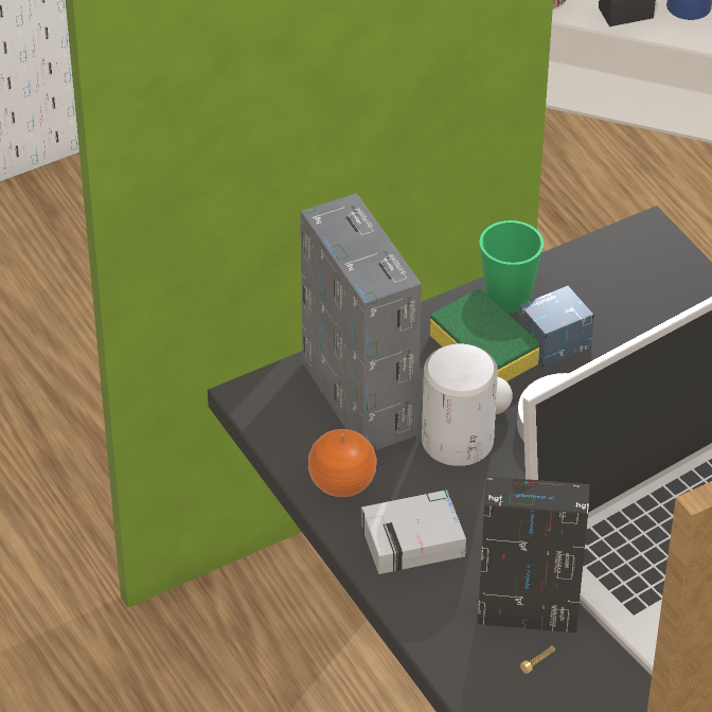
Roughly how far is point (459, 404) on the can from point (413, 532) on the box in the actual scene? 0.14 m
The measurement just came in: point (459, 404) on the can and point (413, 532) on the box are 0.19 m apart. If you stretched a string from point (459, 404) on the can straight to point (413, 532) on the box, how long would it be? 0.19 m
